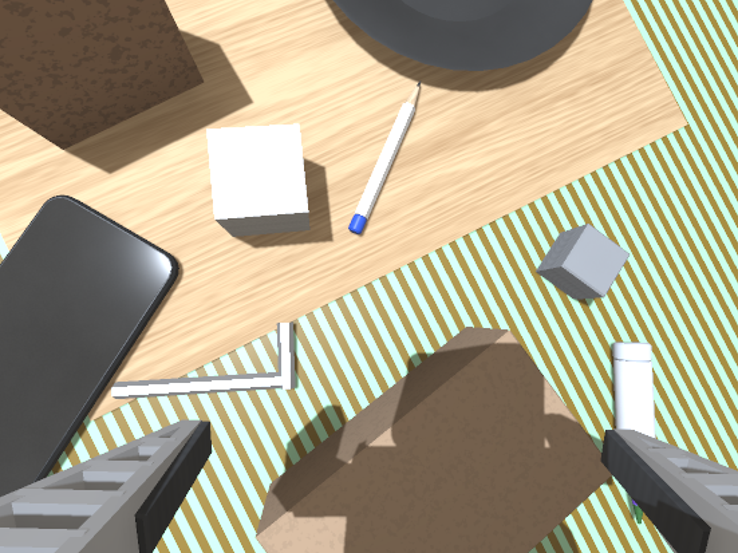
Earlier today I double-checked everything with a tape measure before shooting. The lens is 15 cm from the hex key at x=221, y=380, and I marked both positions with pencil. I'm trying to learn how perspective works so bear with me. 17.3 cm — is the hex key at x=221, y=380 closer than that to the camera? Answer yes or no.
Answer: Yes.
